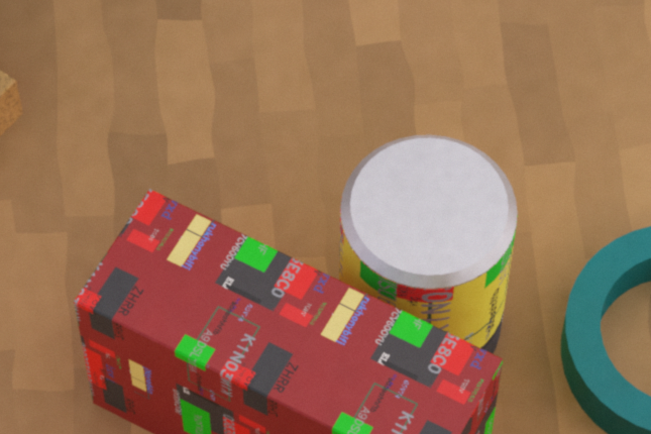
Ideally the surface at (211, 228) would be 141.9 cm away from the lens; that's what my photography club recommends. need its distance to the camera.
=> 100.1 cm, roughly.
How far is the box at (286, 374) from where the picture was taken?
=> About 96.8 cm.
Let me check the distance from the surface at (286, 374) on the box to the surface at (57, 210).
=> ~19.9 cm
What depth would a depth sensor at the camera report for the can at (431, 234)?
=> It's 98.9 cm away.
